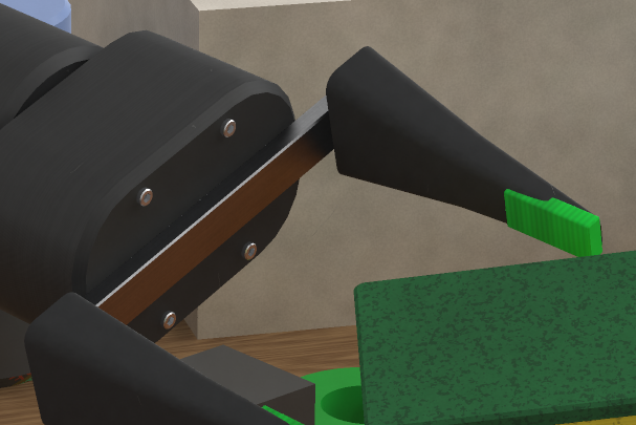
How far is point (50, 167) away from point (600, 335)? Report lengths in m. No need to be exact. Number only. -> 0.16
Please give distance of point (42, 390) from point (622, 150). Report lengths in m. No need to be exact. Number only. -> 0.4
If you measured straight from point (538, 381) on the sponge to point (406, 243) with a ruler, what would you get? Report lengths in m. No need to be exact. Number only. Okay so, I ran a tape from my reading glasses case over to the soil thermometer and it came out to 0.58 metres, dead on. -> 0.39
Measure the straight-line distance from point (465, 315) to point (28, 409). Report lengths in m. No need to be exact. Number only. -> 0.32
